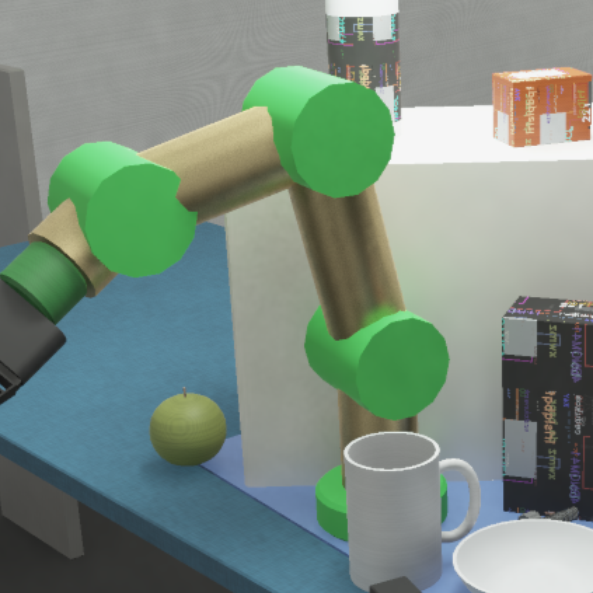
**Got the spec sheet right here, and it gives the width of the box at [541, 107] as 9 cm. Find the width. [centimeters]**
9

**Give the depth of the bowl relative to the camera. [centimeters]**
119

